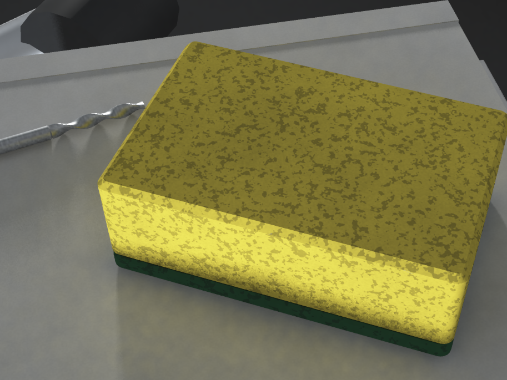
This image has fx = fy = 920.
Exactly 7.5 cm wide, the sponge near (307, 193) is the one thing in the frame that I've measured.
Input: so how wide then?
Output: You said it's 7.5 cm.
